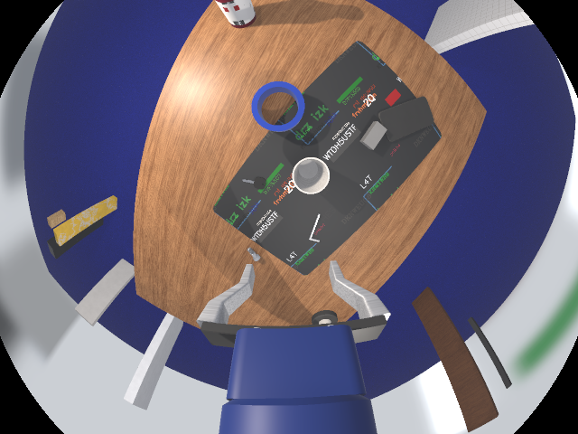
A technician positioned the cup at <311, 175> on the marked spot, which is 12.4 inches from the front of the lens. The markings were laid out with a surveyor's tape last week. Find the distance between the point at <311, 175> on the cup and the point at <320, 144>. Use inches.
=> Straight line: 2.1 inches.
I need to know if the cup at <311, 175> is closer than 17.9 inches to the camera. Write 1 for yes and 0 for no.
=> 1
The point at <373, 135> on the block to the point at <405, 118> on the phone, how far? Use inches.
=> I get 3.1 inches.
